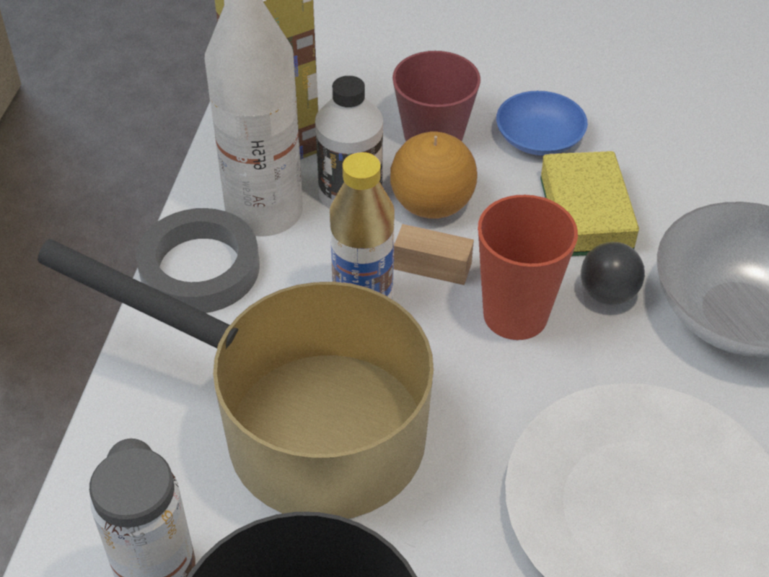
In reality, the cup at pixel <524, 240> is 2.8 in wide.
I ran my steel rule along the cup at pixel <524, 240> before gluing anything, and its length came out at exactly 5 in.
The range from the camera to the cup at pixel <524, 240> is 40.5 in.
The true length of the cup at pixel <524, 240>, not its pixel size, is 5 in.
